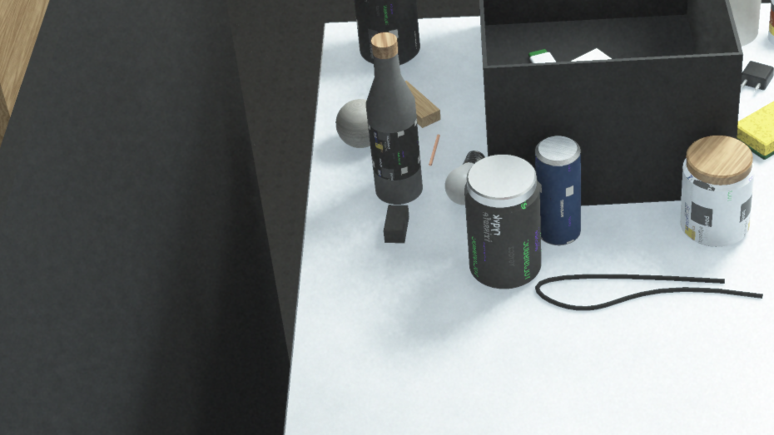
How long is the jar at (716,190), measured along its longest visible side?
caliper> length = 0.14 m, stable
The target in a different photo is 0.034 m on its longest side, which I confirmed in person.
0.14 m.
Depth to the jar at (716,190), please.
~1.96 m.
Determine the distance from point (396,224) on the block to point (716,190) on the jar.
~0.41 m.
